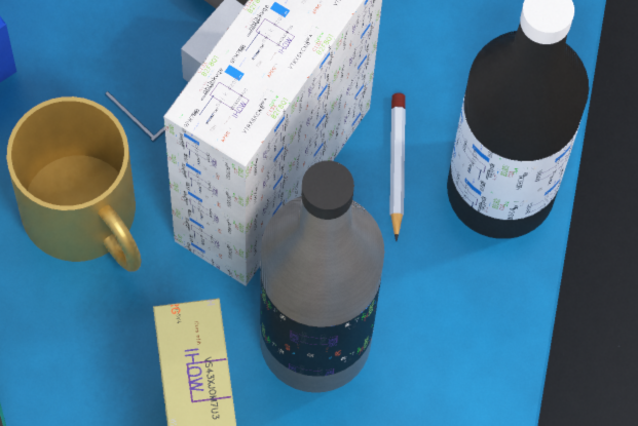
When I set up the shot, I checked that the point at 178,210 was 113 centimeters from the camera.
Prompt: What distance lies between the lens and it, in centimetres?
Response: 113 centimeters

